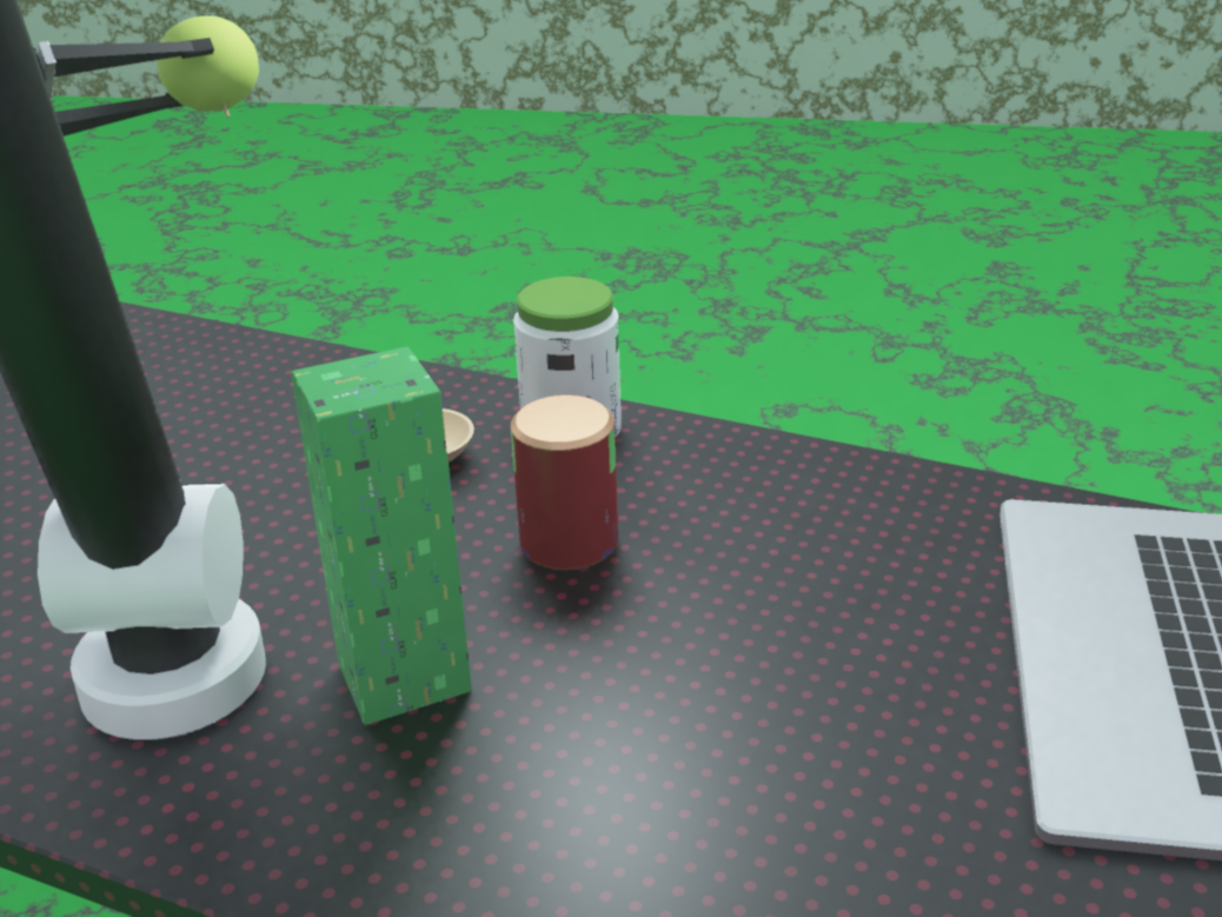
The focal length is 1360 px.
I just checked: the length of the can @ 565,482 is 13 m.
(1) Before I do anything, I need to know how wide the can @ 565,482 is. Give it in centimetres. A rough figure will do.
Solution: 7 centimeters
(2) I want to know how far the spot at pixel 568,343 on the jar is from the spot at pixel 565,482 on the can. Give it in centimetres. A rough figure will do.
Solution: 16 centimeters
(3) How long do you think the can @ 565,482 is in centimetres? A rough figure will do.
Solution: Roughly 13 centimeters. The 13 m figure must have the wrong number or unit.
